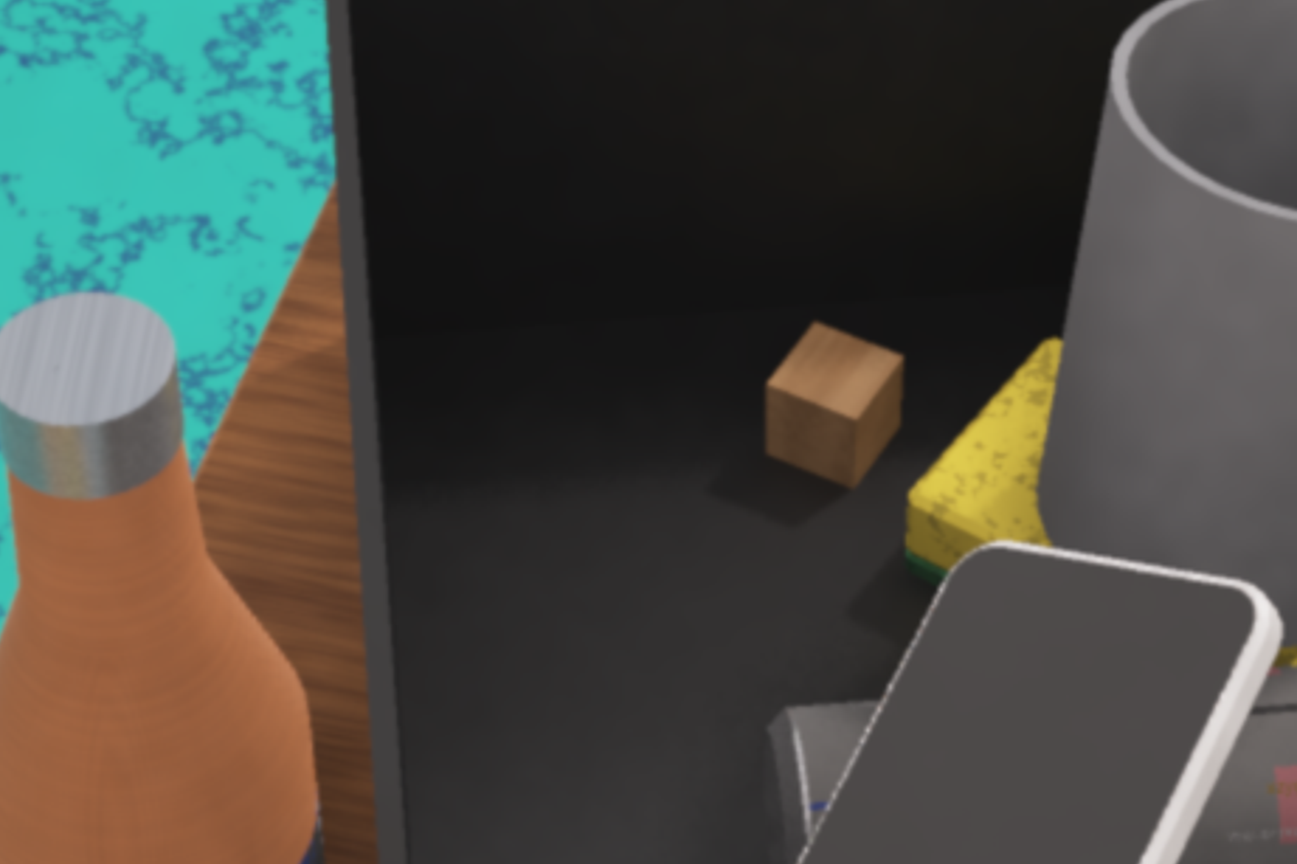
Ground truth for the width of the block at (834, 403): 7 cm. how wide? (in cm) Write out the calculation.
Actual span ≈ 7.0 cm (your figure)
No estimate is needed, so the answer is 7.0 cm.
